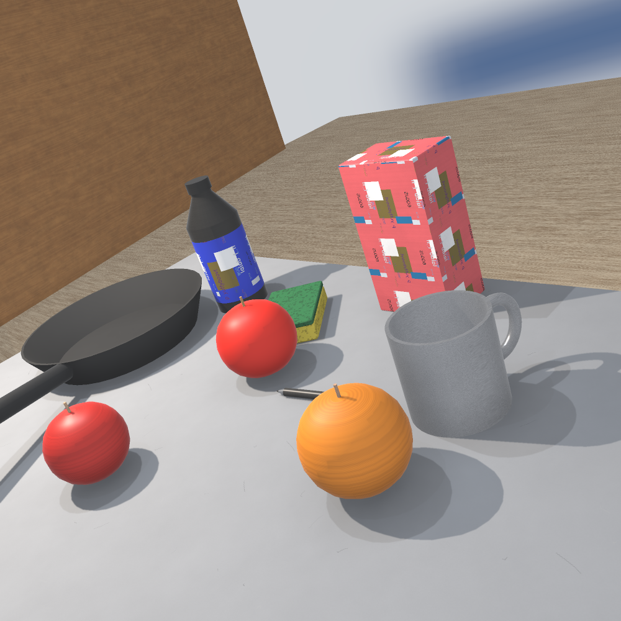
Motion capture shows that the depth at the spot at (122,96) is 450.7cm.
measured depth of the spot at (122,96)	450.7cm
